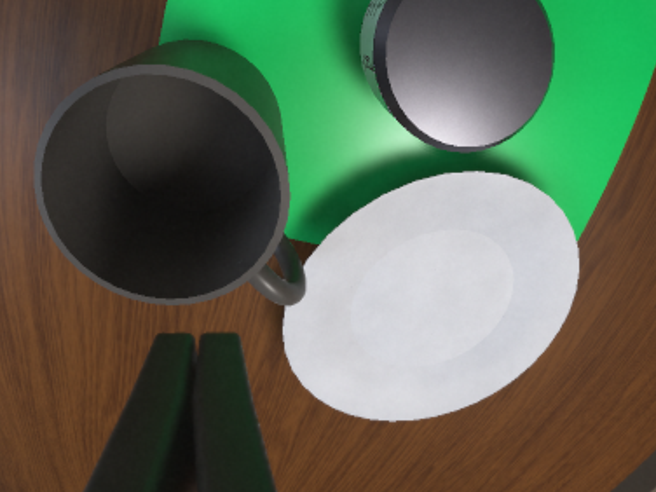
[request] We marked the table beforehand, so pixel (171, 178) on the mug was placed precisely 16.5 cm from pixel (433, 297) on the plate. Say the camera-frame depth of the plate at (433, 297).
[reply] That's 26.8 cm.
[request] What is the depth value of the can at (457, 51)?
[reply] 16.3 cm.
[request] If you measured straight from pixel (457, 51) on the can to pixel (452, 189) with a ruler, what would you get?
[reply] It comes to 7.2 cm.
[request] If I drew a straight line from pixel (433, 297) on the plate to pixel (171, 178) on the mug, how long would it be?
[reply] It comes to 16.5 cm.
